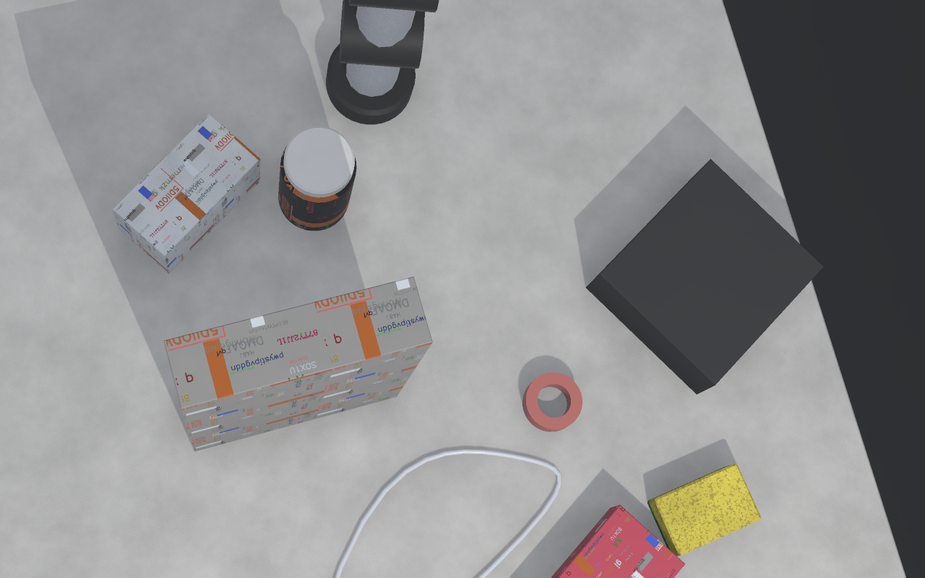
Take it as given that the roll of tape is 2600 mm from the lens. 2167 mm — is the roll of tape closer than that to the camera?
No.

